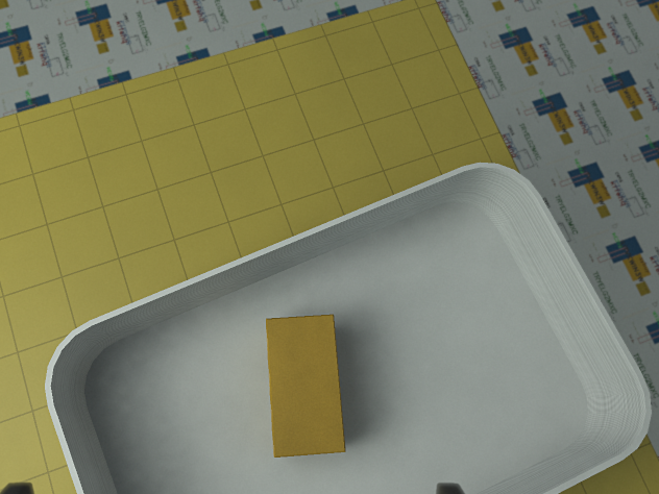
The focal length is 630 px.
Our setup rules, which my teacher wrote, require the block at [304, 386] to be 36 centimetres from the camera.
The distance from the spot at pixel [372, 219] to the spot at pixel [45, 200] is 19.4 centimetres.
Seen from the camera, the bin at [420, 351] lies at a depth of 36 centimetres.
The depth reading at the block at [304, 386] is 31.3 centimetres.
